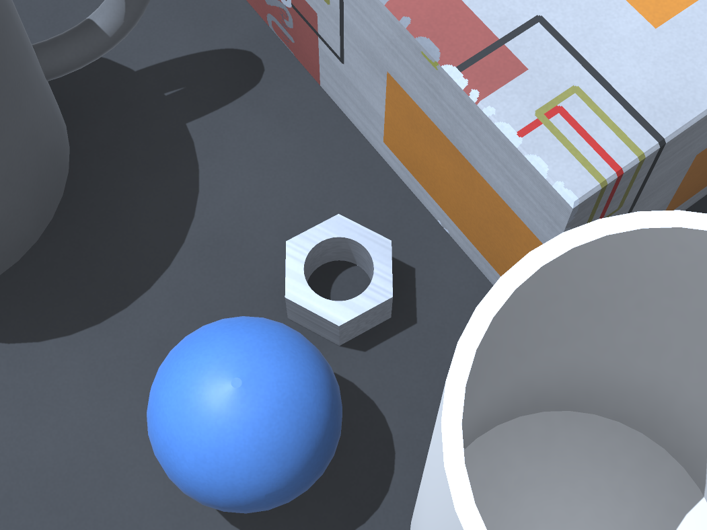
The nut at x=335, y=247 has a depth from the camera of 0.278 m.
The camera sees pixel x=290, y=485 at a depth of 0.234 m.
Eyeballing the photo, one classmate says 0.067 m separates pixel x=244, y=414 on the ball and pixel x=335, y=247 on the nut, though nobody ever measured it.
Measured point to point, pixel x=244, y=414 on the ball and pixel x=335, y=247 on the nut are 0.066 m apart.
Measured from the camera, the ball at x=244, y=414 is 0.225 m away.
